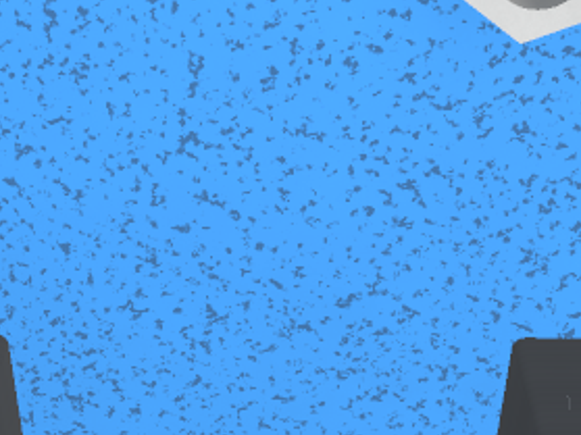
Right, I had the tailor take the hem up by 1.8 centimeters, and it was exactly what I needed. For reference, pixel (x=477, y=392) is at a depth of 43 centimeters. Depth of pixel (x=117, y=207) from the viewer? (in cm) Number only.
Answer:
38.6
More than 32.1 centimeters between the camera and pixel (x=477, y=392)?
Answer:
yes
